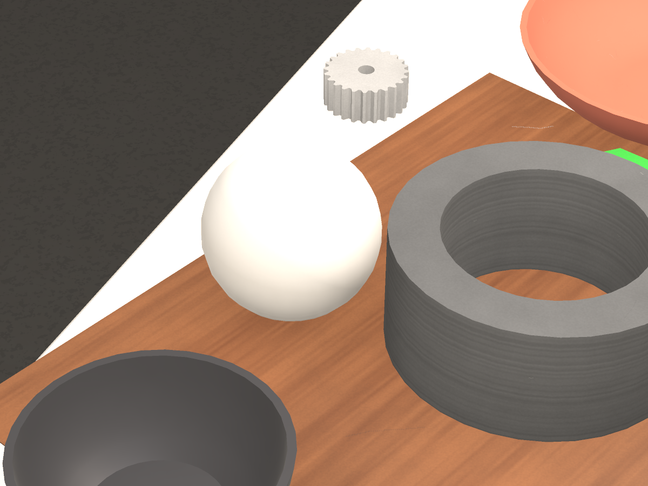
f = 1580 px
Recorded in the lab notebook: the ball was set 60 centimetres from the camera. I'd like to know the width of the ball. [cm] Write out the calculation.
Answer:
Depth = 60.0 cm (as stated)
Opposite edges: (201, 230), (381, 230)
Apparent span = 381 - 201 = 180 px
Real span = depth * apparent span / focal length = 60.0 * 180 / 1580 = 6.8 cm
